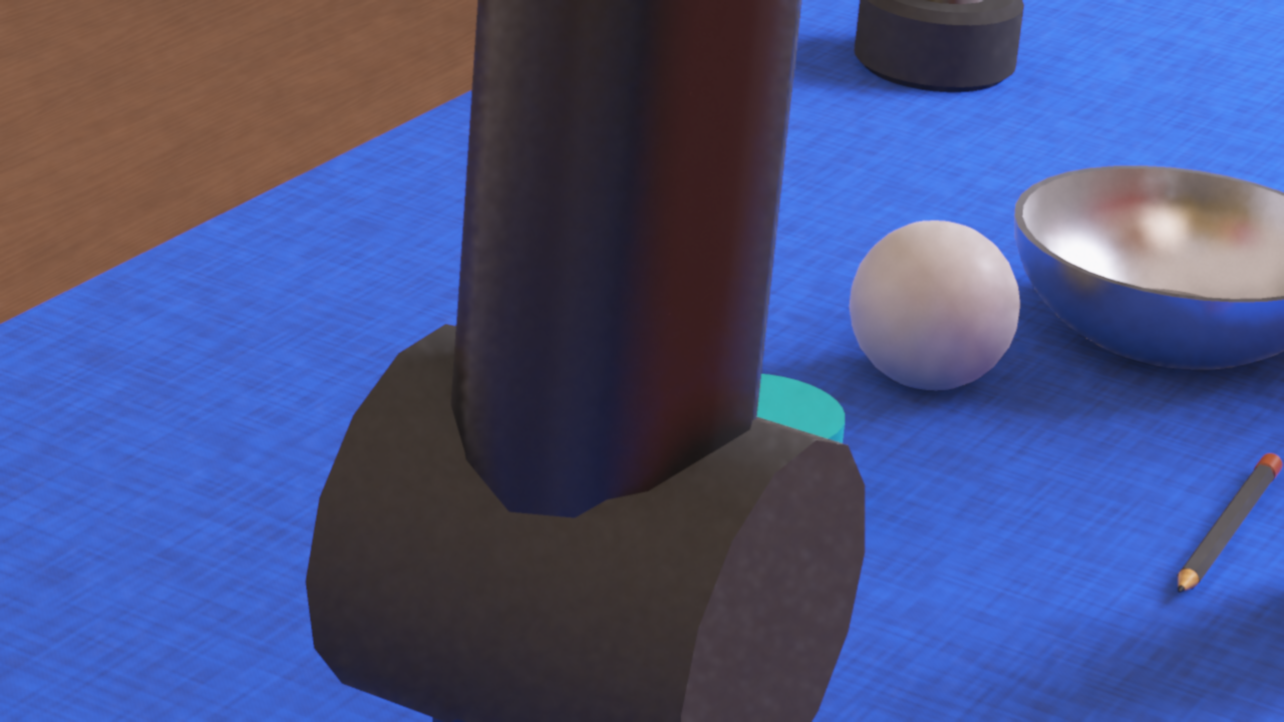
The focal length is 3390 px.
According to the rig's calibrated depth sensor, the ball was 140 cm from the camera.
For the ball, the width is 7 cm.
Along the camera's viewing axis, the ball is 140 cm out.
